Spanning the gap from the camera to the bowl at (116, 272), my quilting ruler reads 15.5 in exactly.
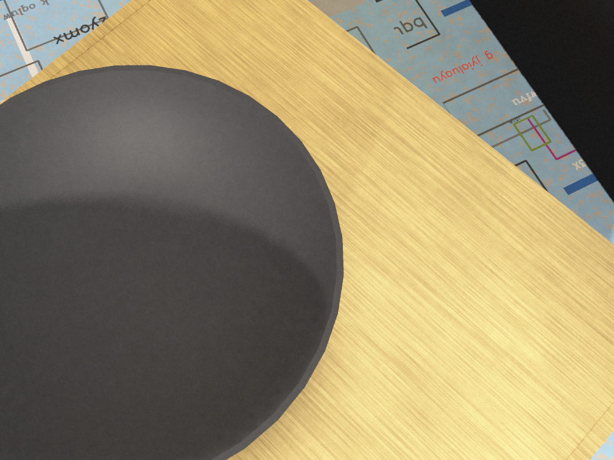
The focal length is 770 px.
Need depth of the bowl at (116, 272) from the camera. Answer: 15.5 in.
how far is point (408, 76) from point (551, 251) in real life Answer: 13.8 in.
